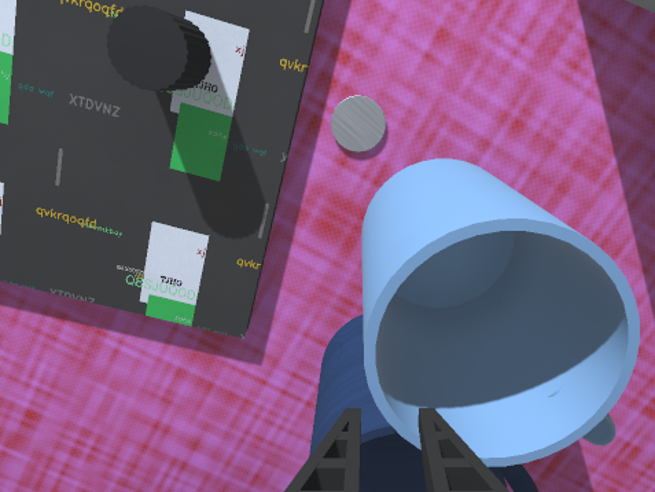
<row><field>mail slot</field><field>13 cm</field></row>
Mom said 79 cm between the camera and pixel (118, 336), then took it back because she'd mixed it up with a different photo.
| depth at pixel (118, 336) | 25 cm |
